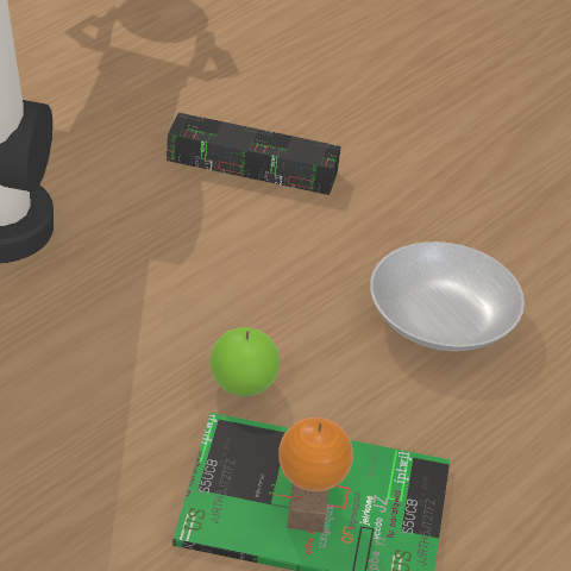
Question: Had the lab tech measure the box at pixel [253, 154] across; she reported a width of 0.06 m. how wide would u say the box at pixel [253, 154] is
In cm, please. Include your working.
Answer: Physical span = 6.0 cm (from the question)
There's nothing to calculate: the width is 6.0 cm.
